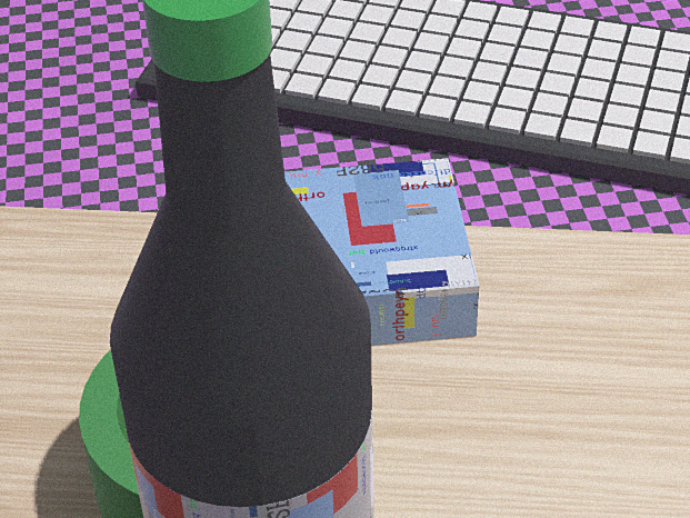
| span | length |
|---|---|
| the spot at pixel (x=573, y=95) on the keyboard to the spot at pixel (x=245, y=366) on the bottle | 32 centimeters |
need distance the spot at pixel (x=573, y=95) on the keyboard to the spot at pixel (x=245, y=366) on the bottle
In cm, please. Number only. 32
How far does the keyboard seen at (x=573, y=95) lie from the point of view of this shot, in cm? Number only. 56.7
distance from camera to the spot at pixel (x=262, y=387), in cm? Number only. 28.1
